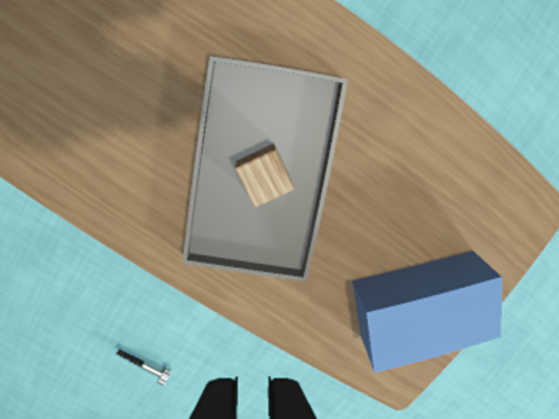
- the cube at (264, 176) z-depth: 12.7 in
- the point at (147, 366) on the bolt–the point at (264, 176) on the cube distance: 8.1 in
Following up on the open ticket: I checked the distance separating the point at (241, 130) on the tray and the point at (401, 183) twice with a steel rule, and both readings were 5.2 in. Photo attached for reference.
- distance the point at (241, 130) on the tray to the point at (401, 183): 5.2 in
